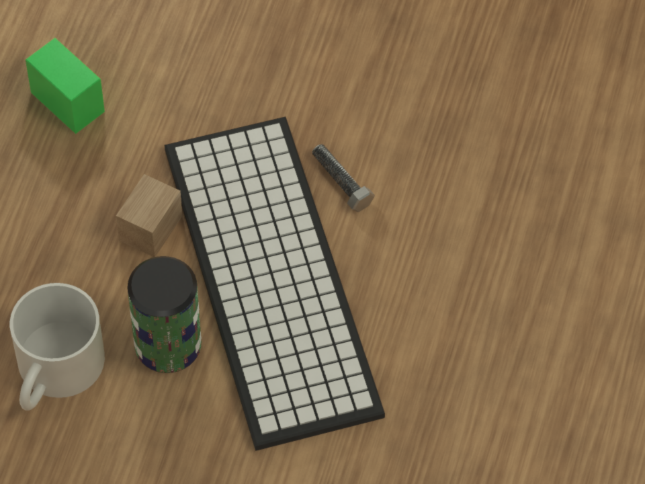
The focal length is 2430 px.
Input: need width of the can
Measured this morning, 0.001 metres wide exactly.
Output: It looks closer to 0.07 metres, so I'd double-check that 0.001 metres.
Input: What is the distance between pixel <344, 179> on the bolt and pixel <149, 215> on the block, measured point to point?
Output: 0.21 metres
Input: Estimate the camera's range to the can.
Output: 2.28 metres
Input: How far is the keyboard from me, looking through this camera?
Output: 2.42 metres
